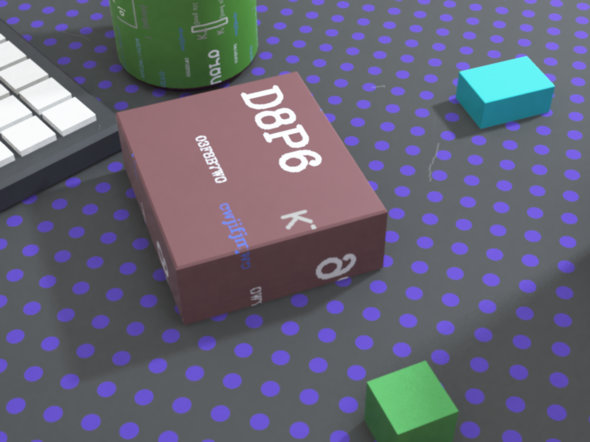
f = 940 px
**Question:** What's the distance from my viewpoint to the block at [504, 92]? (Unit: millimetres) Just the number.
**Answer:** 401

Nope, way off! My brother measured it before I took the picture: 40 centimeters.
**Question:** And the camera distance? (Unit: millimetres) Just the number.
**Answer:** 400

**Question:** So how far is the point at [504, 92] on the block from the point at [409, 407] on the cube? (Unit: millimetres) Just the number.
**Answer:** 172

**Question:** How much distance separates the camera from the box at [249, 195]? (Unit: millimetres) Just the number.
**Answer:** 332

